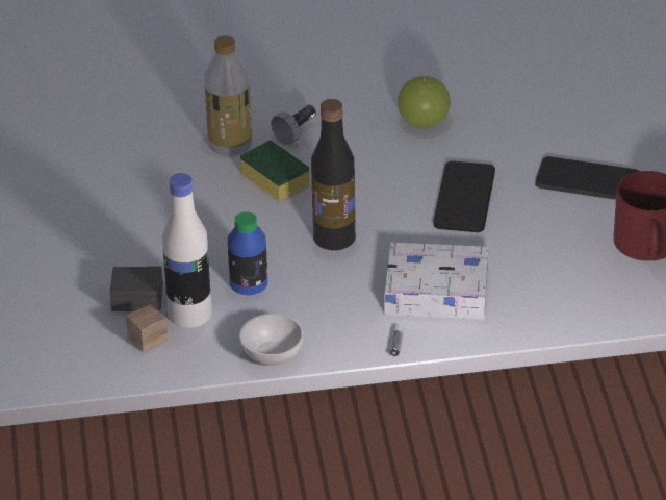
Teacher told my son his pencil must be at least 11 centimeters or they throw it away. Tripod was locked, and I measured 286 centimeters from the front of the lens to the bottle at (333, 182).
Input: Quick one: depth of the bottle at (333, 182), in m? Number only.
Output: 2.86
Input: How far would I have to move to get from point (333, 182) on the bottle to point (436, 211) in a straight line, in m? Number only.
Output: 0.16
